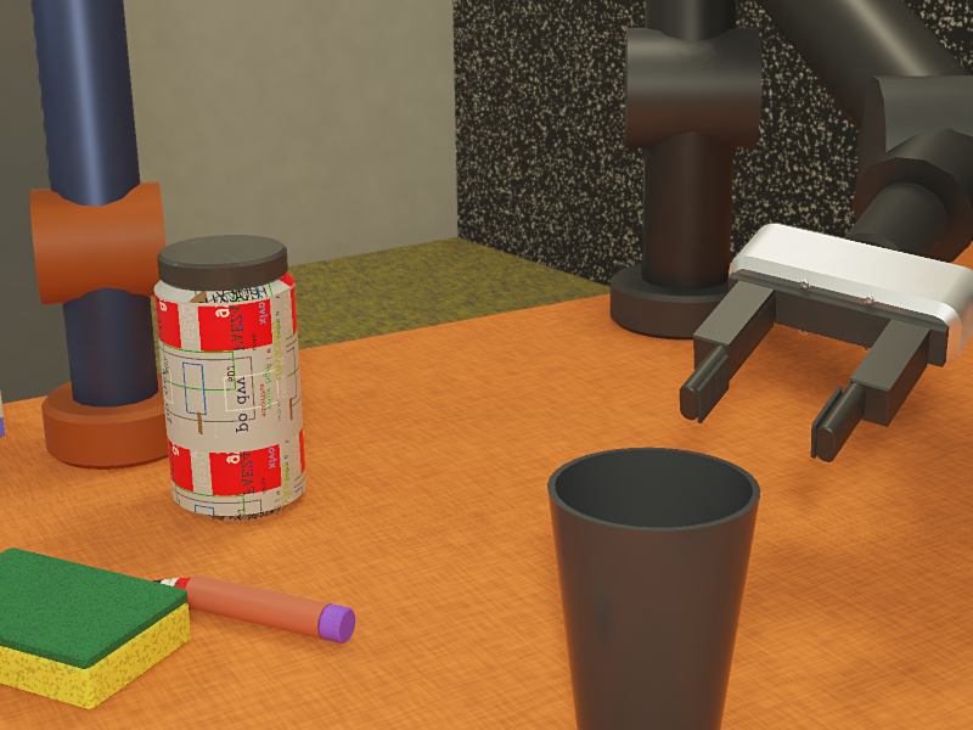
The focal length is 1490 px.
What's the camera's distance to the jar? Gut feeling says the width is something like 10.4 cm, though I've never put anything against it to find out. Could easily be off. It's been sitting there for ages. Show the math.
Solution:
True size: about 7.5 cm
Edge pixels: (162, 381), (299, 373)
Apparent size = sqrt((299 - 162)^2 + (381 - 373)^2) = 137 px
Depth = focal length * true size / apparent size = 1490 * 7.5 / 137 = 81.6 cm
